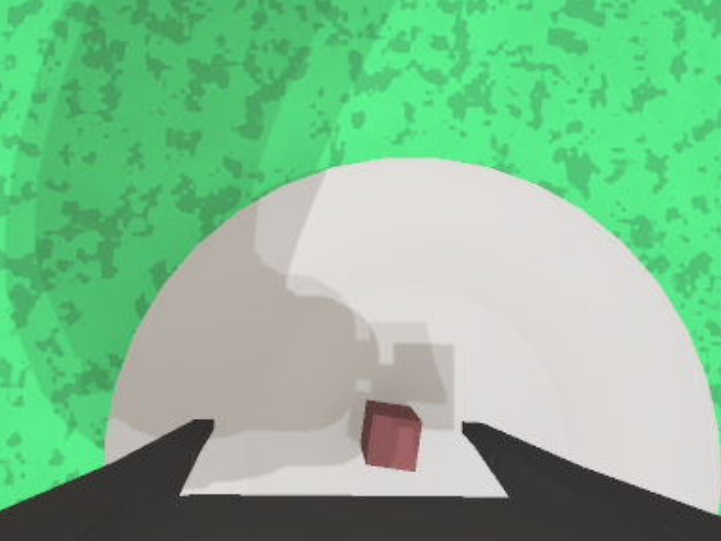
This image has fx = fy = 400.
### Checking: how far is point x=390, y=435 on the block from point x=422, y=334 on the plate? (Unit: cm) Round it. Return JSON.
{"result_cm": 4}

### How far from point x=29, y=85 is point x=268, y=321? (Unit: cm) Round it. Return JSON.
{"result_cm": 15}

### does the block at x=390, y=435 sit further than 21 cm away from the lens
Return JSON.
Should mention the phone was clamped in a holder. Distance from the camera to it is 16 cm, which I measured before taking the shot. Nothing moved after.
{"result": false}

